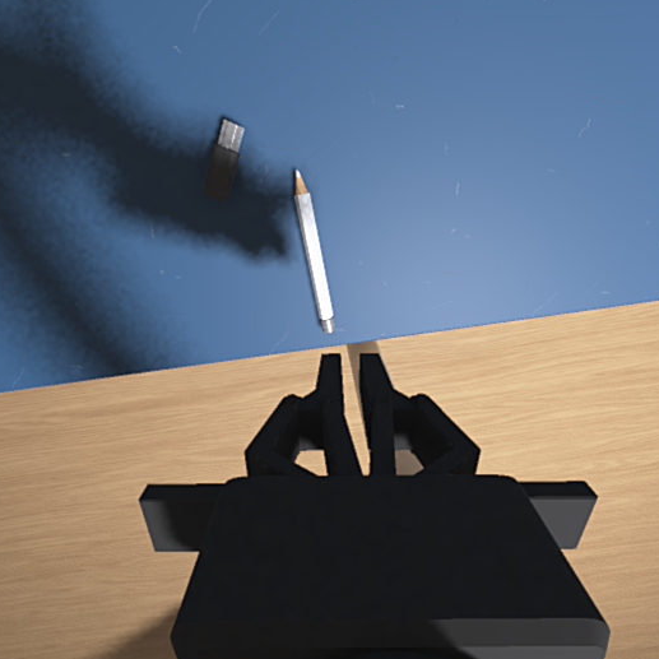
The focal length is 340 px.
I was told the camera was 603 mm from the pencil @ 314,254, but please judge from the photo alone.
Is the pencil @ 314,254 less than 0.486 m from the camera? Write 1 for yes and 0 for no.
1
